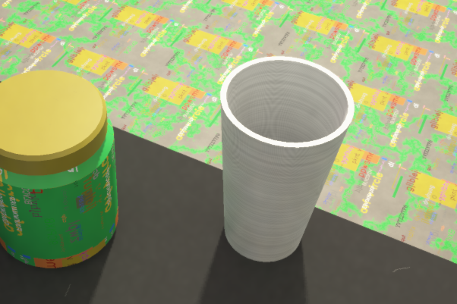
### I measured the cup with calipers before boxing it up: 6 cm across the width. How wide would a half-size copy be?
Going by the figure you gave, it's 3 cm.

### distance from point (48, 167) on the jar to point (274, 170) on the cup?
11.4 cm

